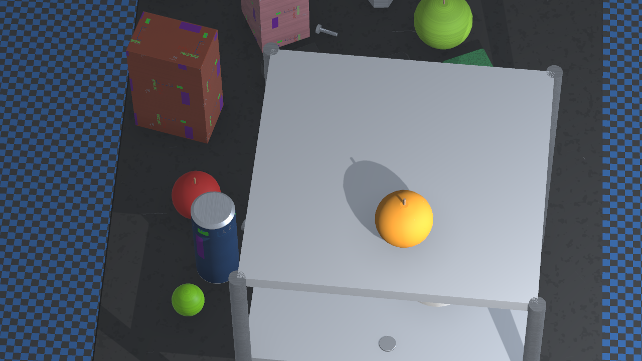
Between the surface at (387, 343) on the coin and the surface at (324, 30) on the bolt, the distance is 2 feet.
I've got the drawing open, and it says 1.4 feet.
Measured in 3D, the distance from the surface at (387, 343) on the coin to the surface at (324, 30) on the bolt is 1.4 feet.
